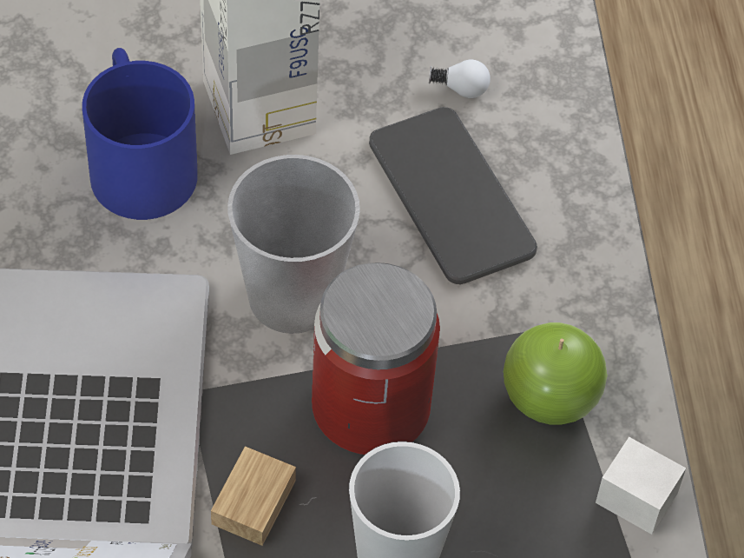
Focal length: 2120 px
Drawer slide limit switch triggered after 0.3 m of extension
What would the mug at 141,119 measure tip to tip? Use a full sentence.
The true length of the mug at 141,119, not its pixel size, is 0.11 m.
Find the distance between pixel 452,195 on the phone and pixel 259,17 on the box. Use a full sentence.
In the real scene, pixel 452,195 on the phone and pixel 259,17 on the box are separated by 0.2 m, point to point.
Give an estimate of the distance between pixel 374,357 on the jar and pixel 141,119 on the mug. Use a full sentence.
The segment joining pixel 374,357 on the jar and pixel 141,119 on the mug has a length of 0.33 m.
